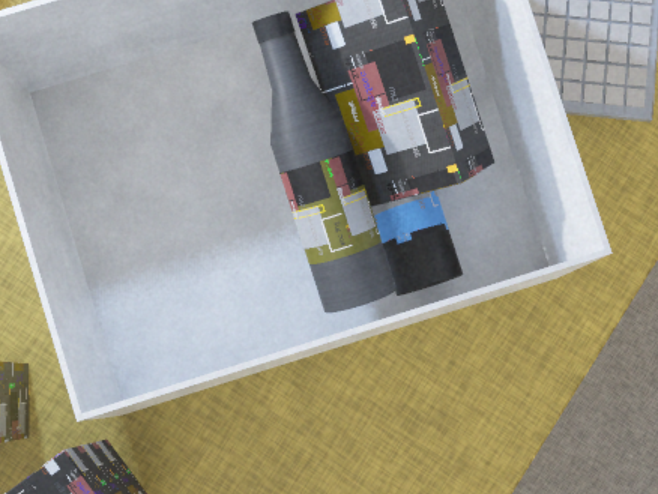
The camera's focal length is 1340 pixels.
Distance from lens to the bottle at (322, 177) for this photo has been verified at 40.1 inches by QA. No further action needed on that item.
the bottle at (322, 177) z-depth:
40.1 inches.
